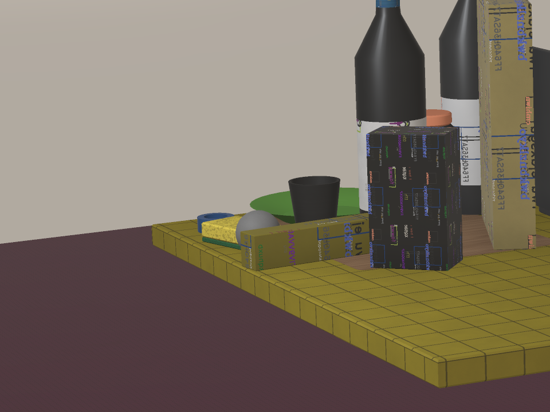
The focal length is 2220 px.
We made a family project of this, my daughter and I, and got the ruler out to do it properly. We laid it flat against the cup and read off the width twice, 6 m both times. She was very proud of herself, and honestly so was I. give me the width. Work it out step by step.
6 m can't be right, so I'll go by the picture.
Distance from the camera: about 282.3 cm
Opposite edges: (291, 201), (338, 194)
Size in pixels = sqrt((338 - 291)^2 + (201 - 194)^2) = 48 px
True size = distance from the camera * size in pixels / focal length = 282.3 * 48 / 2220 = 6.1 cm
